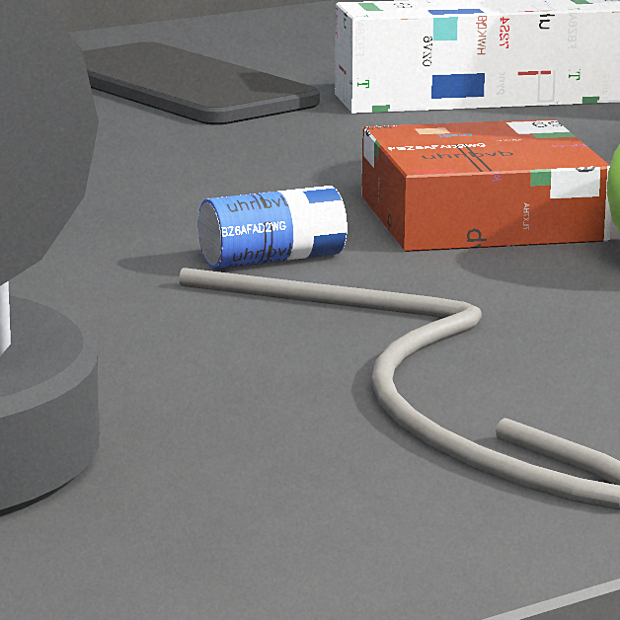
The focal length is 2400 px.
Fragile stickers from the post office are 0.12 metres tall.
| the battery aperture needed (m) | 0.026 |
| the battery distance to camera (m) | 0.883 |
